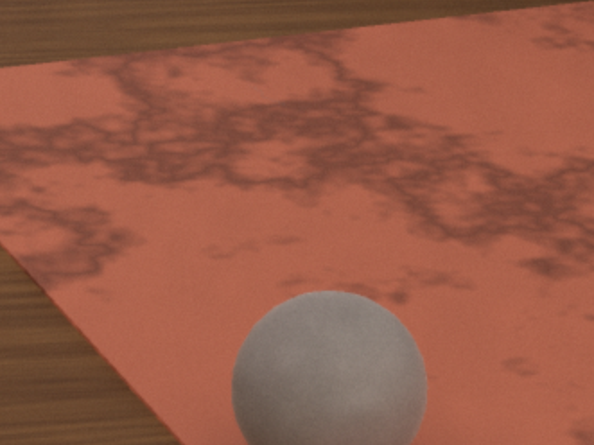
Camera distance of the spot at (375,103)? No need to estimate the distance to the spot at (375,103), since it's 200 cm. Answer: 200 cm.
